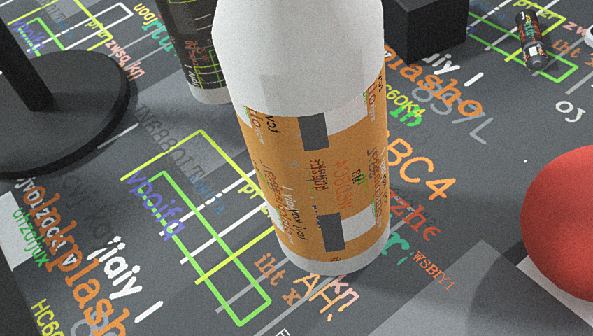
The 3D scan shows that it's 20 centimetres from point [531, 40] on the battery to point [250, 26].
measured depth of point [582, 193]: 18 centimetres
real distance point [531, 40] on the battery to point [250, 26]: 20 centimetres
